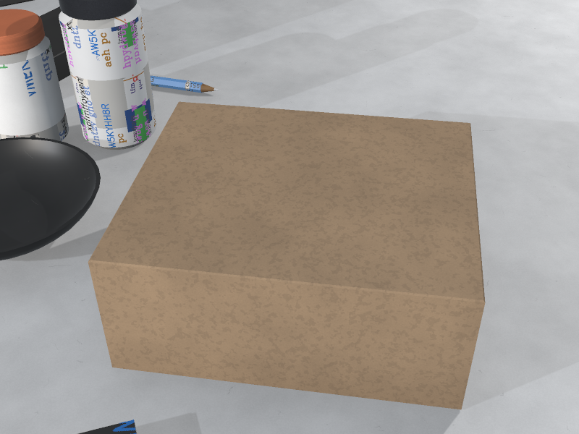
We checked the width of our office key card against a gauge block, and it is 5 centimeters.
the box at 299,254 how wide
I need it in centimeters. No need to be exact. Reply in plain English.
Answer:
The box at 299,254: about 20 centimeters.
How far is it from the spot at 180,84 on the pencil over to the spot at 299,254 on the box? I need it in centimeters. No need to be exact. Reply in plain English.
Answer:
Around 36 centimeters, point to point.
